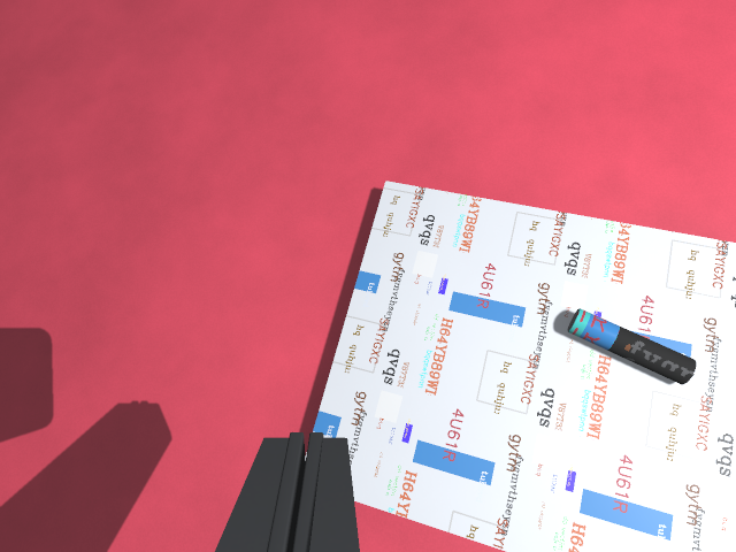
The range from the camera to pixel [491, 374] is 7.9 inches.
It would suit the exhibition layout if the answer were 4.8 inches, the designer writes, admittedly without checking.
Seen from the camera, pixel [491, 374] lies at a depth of 7.9 inches.
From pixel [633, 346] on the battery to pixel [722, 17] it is 7.1 inches.
